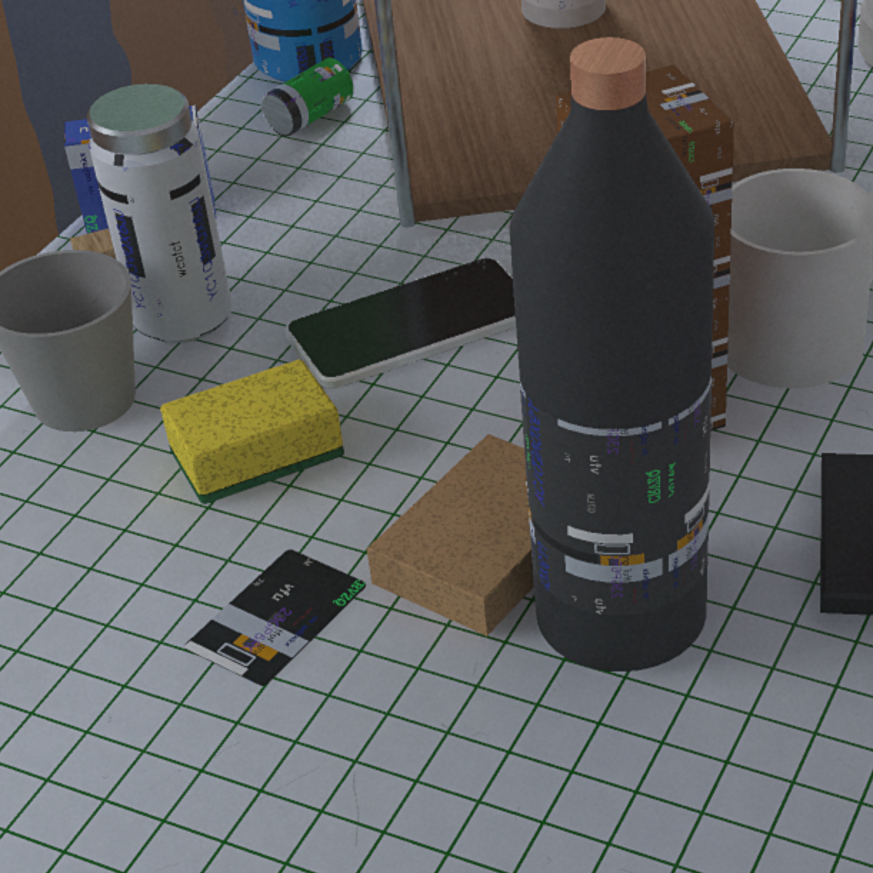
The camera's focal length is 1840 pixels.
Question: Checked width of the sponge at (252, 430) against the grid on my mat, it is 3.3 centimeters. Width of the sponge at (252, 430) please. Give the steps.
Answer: Real size ≈ 3.3 cm (your figure)
There's nothing to calculate: the width is 3.3 cm.
